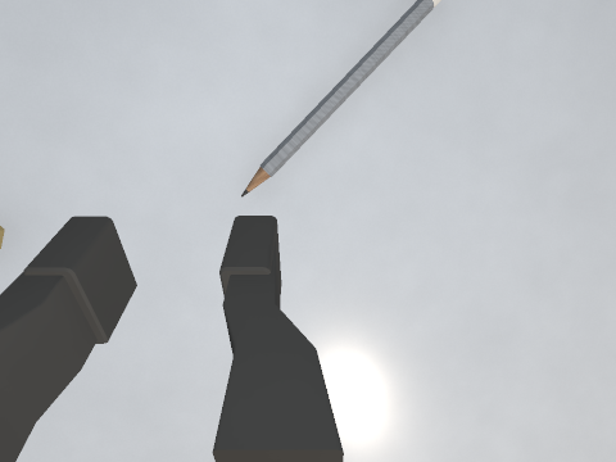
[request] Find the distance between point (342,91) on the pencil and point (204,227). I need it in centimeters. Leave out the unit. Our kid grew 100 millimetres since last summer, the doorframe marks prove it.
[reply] 9
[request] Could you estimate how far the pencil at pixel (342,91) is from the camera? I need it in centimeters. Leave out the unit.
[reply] 17.1
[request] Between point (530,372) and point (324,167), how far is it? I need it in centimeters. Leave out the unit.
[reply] 17
